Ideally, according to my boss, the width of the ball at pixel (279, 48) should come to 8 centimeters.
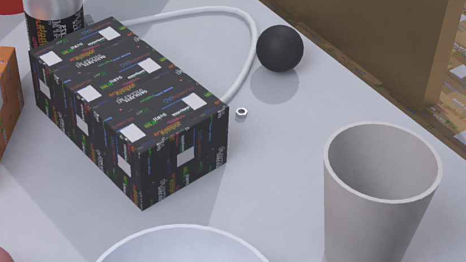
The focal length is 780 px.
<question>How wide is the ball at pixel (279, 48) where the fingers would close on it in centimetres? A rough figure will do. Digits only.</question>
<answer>5</answer>
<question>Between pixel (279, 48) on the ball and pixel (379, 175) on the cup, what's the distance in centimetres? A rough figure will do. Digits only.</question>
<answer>20</answer>
